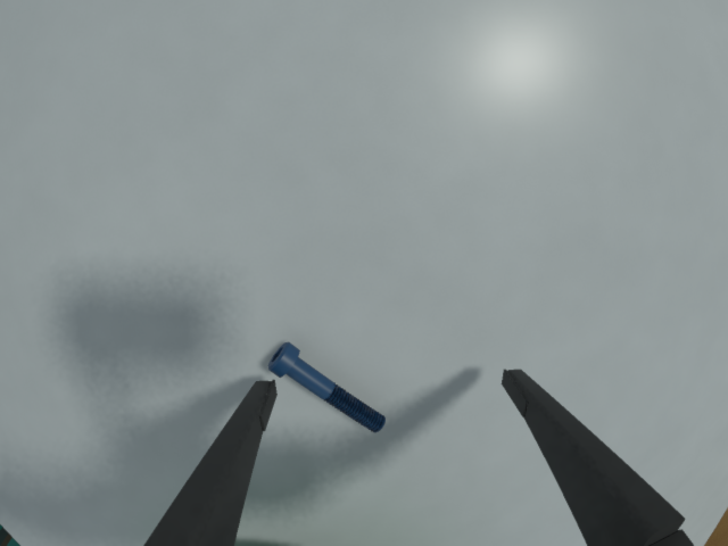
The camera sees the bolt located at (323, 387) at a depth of 124 mm.
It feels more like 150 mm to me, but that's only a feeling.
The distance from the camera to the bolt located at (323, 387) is 124 mm.
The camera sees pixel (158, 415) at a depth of 135 mm.
